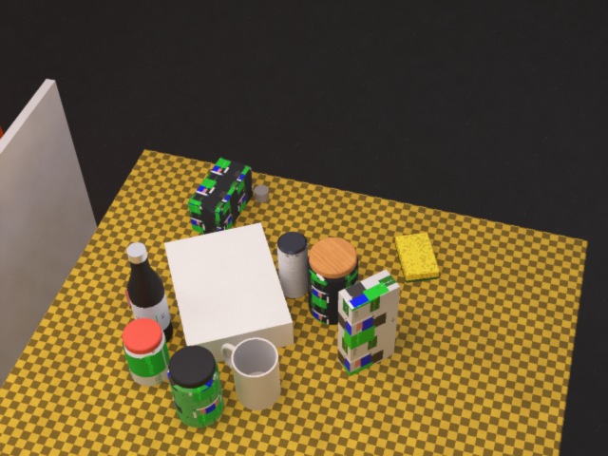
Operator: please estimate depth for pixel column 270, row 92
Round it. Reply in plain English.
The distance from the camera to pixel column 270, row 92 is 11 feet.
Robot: Depth: 11 feet.
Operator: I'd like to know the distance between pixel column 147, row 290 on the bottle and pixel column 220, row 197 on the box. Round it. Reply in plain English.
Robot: 1 foot
